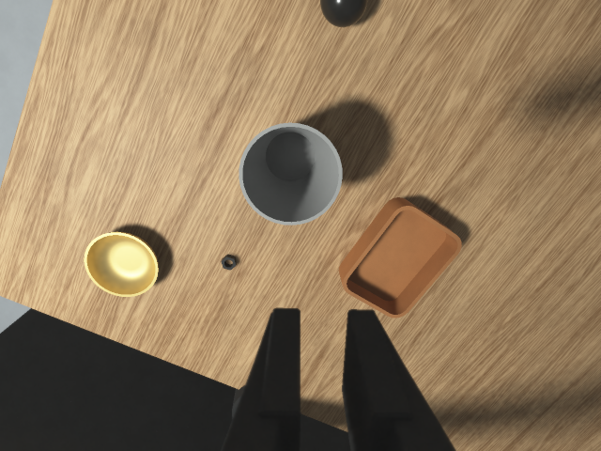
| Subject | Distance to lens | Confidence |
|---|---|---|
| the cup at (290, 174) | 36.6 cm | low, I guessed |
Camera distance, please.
The camera is 38.6 cm from the cup at (290, 174).
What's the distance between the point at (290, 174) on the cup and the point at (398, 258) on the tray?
Roughly 17 cm.
